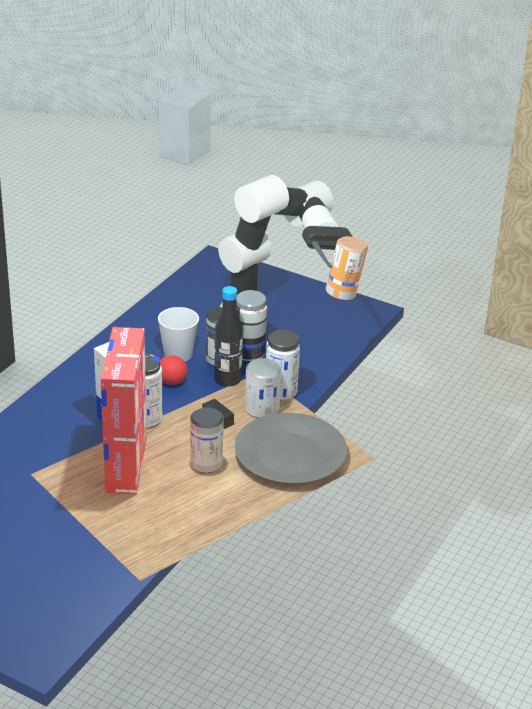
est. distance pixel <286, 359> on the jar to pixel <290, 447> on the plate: 0.2 m
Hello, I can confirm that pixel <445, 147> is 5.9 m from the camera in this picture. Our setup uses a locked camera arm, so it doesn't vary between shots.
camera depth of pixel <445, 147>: 5.9 m
